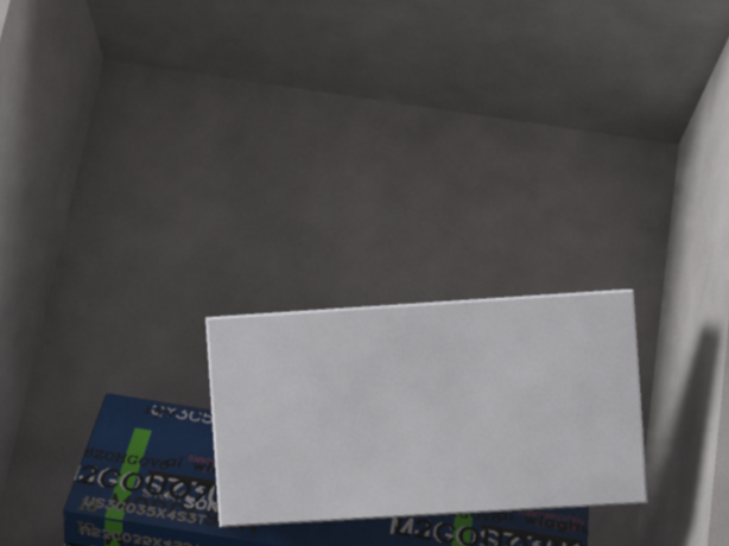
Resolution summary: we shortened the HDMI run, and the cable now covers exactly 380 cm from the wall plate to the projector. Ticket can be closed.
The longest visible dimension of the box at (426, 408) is 15 cm.
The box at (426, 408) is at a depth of 59 cm.
